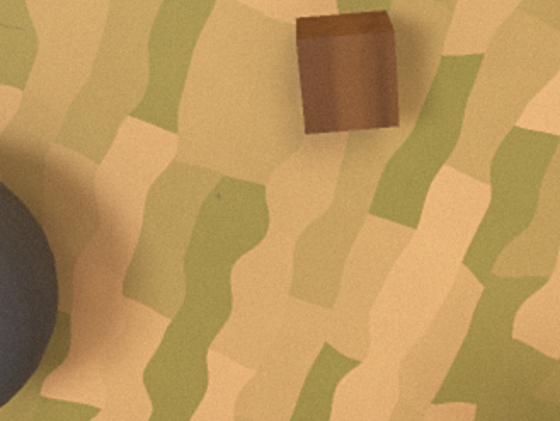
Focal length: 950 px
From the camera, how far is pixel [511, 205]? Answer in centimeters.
20.9 centimeters
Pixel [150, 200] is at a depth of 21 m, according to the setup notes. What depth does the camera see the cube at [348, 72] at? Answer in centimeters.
17.9 centimeters
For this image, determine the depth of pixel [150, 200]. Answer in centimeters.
I think there's been a mix-up: it looks like 21 centimeters, not 21 m.
